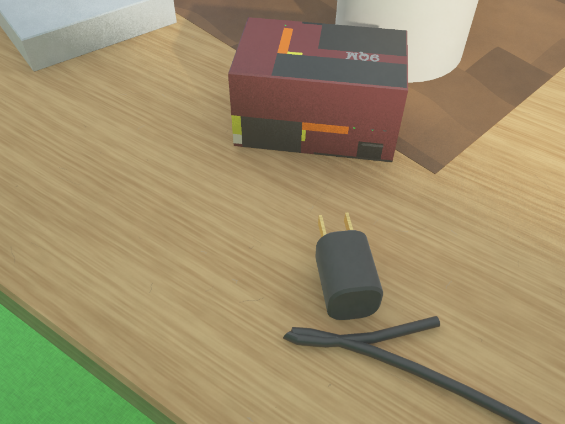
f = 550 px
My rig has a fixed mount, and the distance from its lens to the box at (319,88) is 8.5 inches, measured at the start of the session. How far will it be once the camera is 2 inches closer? 6.5 inches
